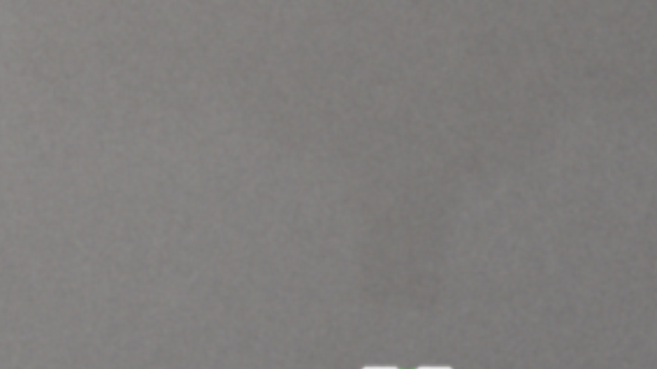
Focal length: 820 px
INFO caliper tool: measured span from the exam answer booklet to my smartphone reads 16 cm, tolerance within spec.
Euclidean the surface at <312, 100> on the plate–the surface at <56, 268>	5 cm
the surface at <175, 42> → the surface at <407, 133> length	4 cm
